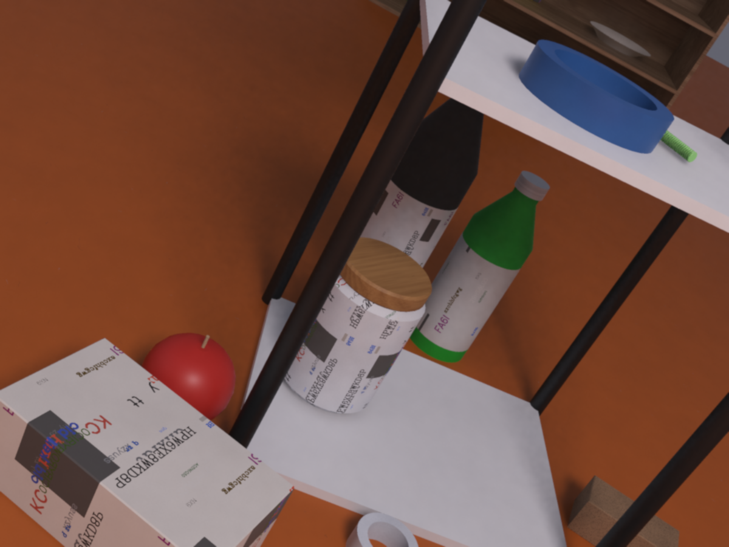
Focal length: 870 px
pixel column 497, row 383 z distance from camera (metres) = 0.888
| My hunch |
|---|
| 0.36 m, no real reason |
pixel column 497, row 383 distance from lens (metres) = 0.888
